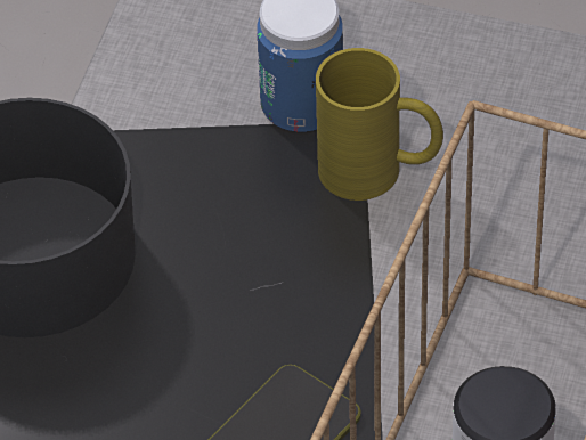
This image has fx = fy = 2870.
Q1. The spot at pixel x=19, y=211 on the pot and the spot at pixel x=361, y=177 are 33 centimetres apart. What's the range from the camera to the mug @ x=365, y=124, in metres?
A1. roughly 2.68 meters

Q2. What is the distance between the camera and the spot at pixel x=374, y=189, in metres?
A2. roughly 2.75 meters

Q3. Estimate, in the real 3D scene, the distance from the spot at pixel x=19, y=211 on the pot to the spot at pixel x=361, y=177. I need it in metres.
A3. 0.33 meters

